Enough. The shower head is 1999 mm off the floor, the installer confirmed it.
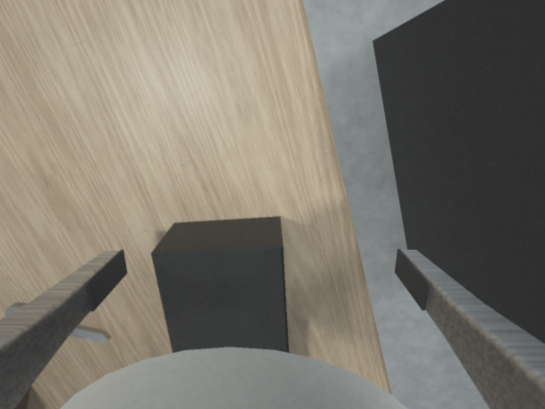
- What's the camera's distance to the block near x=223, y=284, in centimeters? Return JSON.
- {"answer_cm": 12.2}
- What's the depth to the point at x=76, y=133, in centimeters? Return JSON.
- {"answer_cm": 13.3}
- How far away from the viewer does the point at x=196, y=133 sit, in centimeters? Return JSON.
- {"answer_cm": 13.4}
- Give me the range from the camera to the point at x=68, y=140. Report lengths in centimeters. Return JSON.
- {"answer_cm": 13.4}
